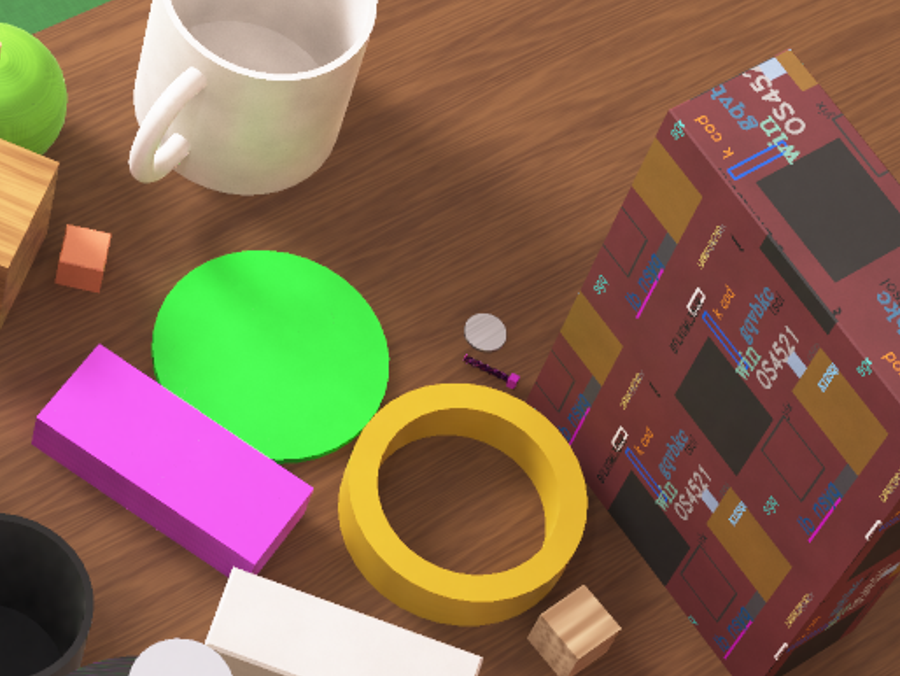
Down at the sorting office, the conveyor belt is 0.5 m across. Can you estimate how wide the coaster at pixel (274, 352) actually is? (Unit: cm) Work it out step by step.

Depth ≈ 126.0 cm
Edges: (178, 282), (373, 413)
Span in pixels = √((373 − 178)² + (413 − 282)²) = 235 px
Focal length ≈ 3030 px
Real span = depth × span in pixels ÷ focal length = 126.0 × 235 ÷ 3030 = 9.8 cm
